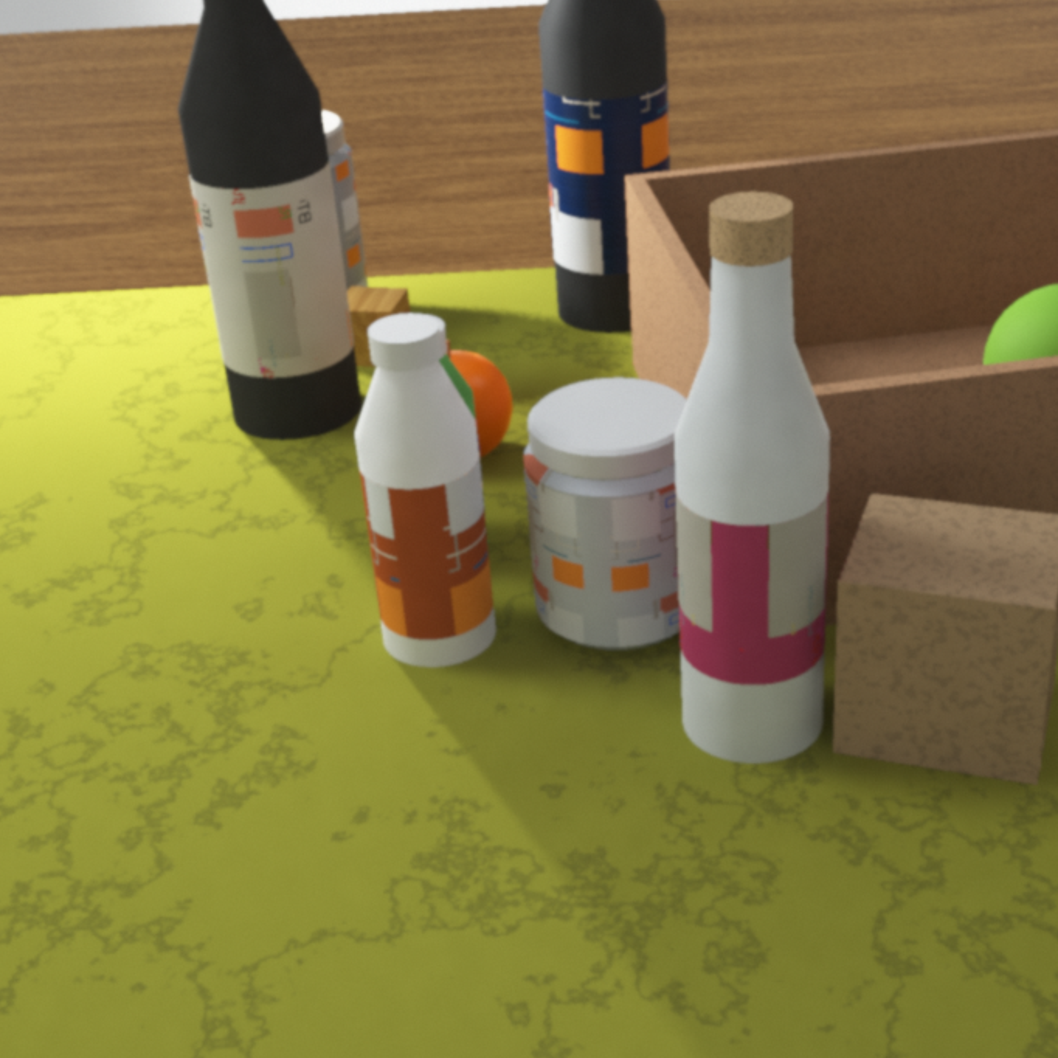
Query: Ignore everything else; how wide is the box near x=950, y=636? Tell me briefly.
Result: Close to 8.5 cm.
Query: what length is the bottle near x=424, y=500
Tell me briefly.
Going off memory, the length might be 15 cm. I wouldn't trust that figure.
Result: Around 16.2 cm, longest side.
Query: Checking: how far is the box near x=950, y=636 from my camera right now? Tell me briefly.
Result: 66.5 cm from the camera.
